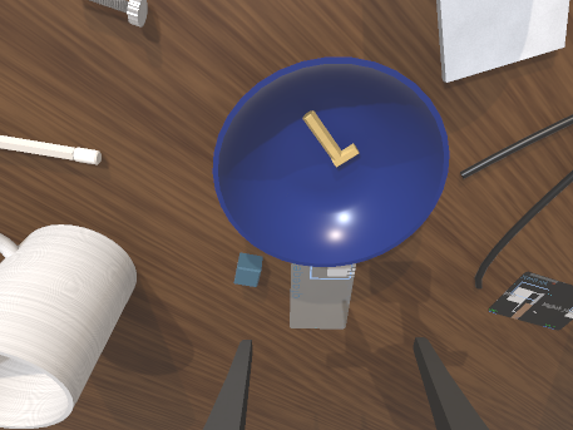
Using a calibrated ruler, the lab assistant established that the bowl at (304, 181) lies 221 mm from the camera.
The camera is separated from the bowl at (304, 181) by 221 mm.
